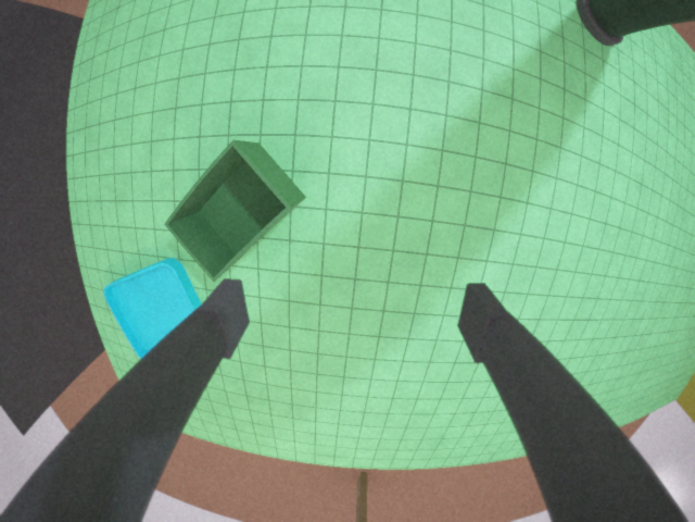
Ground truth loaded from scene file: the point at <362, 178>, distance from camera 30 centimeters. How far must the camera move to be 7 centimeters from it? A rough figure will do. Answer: Going by the figure you gave, it's 23 centimeters.
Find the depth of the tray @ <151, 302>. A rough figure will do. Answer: That's 37 centimeters.
